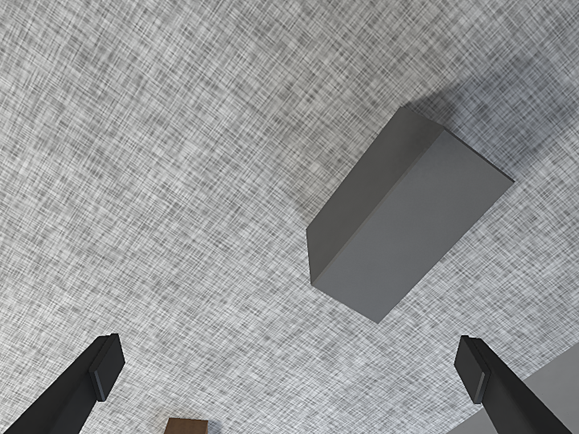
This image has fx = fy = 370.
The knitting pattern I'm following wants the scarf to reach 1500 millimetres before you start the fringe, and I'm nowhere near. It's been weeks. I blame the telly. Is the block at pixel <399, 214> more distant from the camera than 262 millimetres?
Nope.

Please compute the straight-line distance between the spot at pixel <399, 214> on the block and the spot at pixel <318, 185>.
Roughly 91 millimetres.

